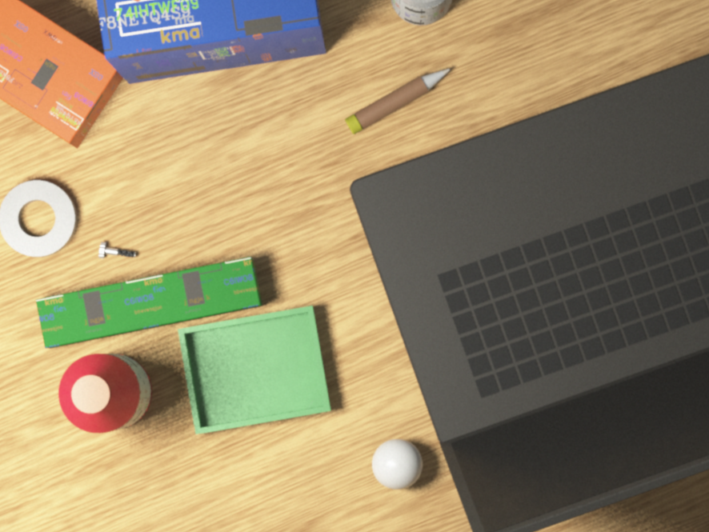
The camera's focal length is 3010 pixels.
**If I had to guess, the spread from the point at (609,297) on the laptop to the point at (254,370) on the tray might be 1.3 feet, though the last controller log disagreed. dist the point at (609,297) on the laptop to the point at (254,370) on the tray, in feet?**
around 1 foot

